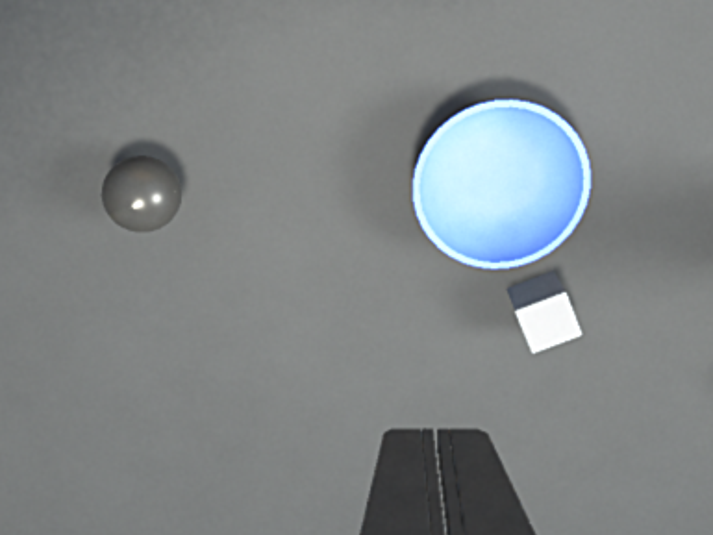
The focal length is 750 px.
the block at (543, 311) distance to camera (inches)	15
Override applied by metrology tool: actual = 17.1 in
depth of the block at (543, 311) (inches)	17.1
